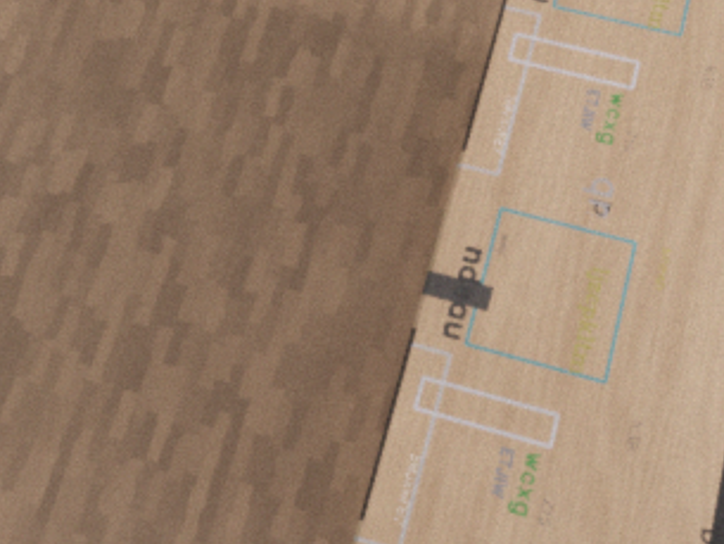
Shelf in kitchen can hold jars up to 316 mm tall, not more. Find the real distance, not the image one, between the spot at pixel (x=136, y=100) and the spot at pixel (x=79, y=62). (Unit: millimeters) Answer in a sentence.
The distance is about 104 mm.
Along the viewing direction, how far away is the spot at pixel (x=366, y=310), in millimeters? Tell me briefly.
Roughly 1365 mm.
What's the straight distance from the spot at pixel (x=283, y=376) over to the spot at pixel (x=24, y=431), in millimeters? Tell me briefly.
Close to 330 mm.
